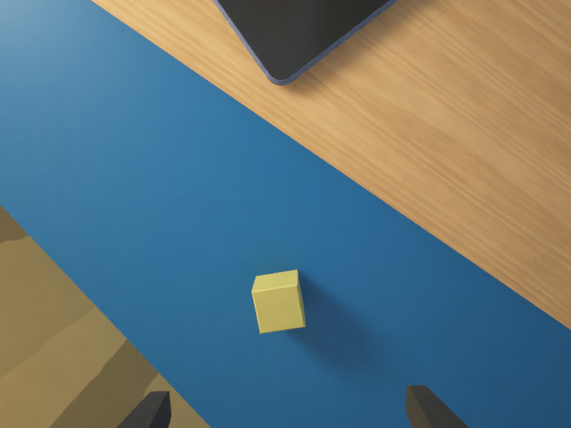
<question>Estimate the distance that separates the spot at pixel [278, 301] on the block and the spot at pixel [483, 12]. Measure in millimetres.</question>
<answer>~208 millimeters</answer>
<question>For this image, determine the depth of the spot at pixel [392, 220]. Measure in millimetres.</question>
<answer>About 233 millimeters from the camera.</answer>
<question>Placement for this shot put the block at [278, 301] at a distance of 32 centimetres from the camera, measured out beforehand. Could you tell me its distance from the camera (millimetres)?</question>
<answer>320 millimeters, going by the figure you gave.</answer>
